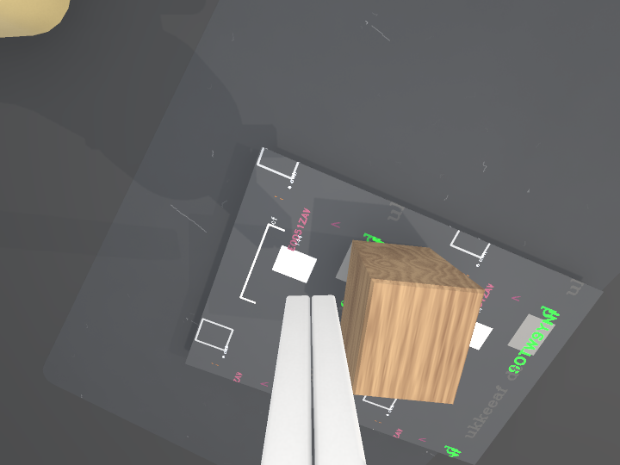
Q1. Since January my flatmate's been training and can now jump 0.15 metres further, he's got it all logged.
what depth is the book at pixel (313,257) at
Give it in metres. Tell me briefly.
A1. 0.173 metres or so.

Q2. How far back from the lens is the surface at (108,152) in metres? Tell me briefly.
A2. 0.172 metres.

